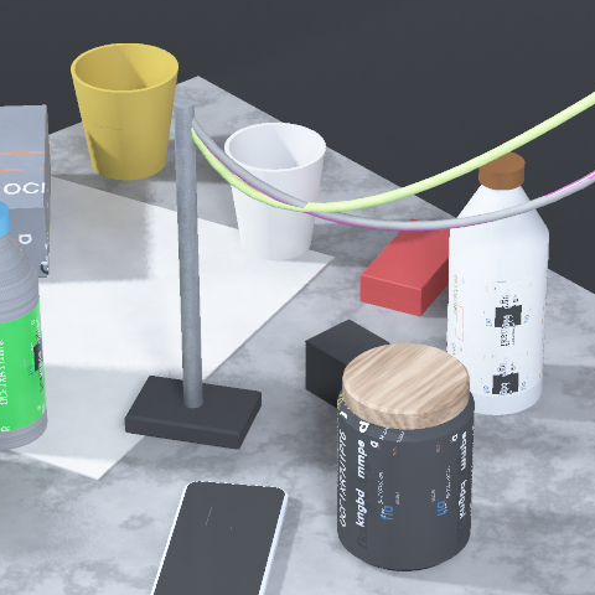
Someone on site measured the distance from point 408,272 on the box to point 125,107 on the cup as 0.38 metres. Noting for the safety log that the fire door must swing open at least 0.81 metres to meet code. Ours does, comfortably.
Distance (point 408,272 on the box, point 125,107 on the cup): 0.38 metres
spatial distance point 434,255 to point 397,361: 0.43 metres
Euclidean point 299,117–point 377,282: 2.5 metres
